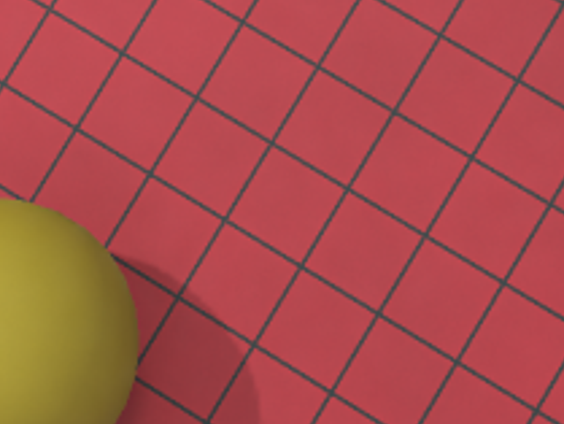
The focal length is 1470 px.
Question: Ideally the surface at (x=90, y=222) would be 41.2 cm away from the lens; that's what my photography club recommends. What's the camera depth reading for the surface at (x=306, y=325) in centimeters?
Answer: 36.6 cm

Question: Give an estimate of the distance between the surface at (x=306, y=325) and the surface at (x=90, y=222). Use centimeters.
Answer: 6 cm

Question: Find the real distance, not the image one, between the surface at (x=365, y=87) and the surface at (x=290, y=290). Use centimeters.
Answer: 5.4 cm

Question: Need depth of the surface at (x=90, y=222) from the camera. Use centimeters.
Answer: 37.4 cm

